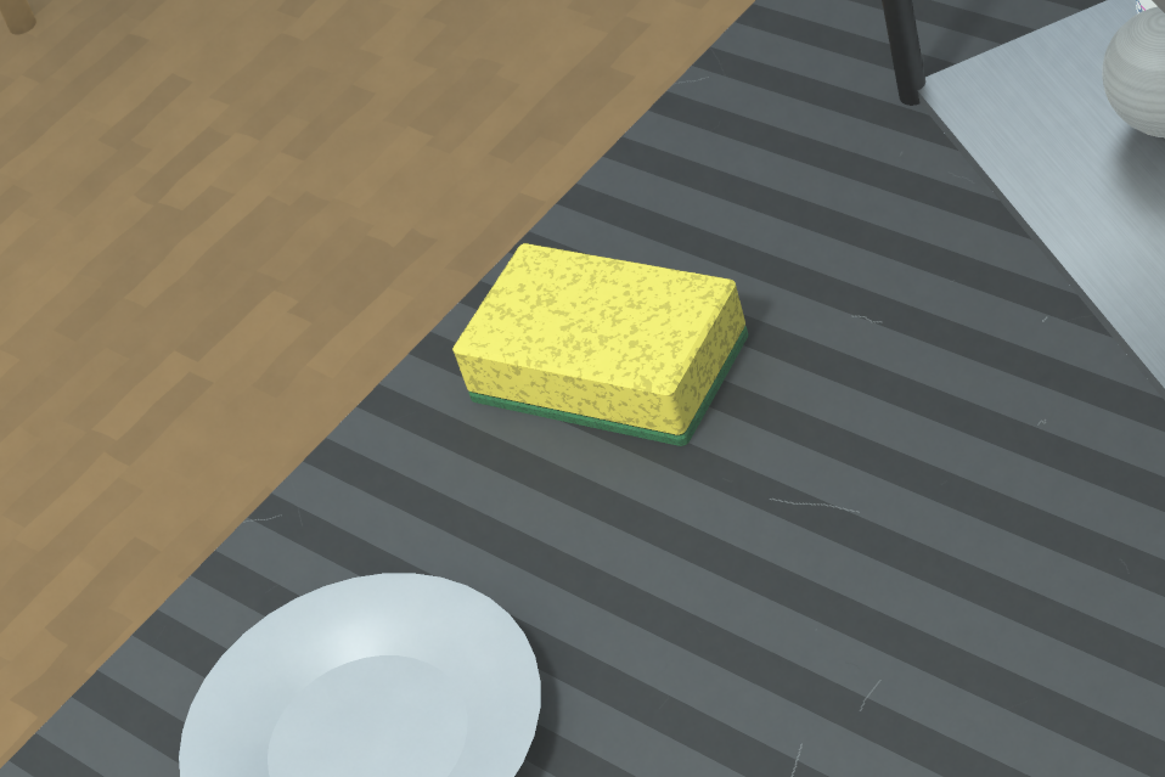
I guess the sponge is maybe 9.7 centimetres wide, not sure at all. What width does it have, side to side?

7.3 centimetres.

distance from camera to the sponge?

106.7 centimetres.

